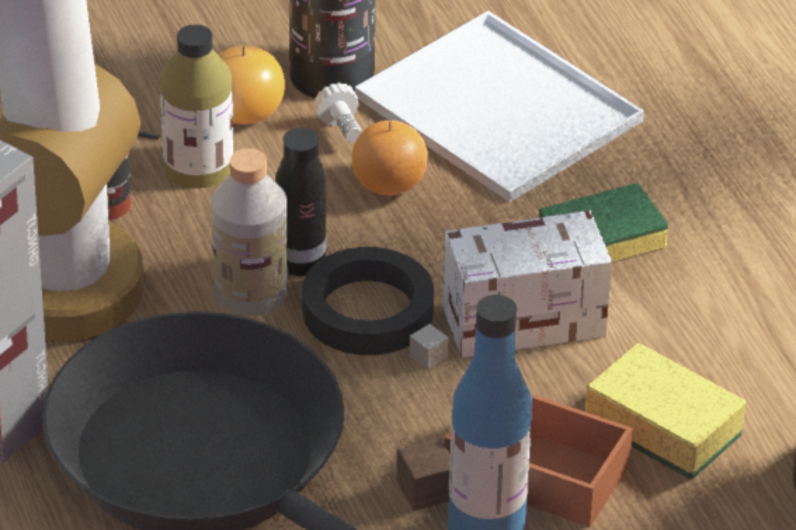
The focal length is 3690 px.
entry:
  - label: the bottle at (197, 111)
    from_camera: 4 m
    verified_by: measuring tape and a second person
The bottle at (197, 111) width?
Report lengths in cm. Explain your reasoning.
Depth = 400.0 cm (your figure)
Opposite edges: (162, 106), (231, 104)
Size in the image = √((231 - 162)² + (106 - 104)²) = 69 px
Real size = depth · size in the image / focal length = 400.0 · 69 / 3690 = 7.5 cm
